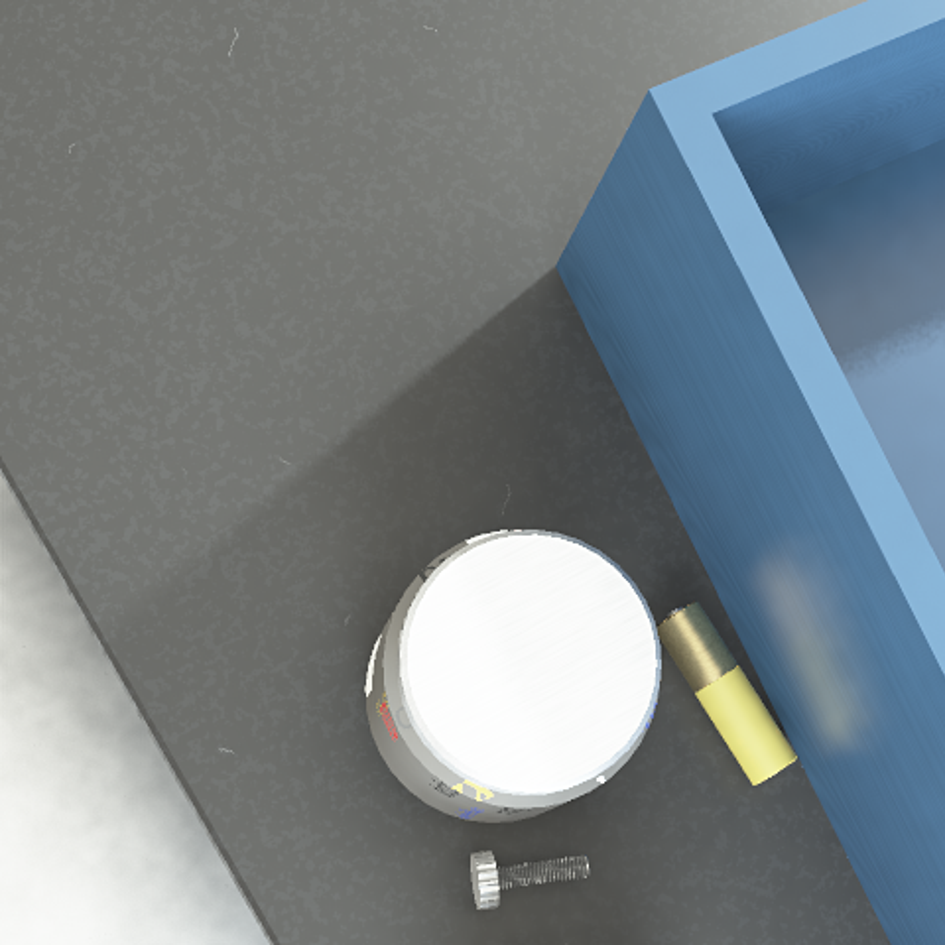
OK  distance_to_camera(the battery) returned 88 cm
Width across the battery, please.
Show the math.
Distance = 88.0 cm (as stated)
Opposite edges: (702, 706), (746, 678)
Size in the image = sqrt((746 - 702)^2 + (706 - 678)^2) = 52 px
Focal length ≈ 2250 px
Physical size = distance * size in the image / focal length = 88.0 * 52 / 2250 = 2.0 cm
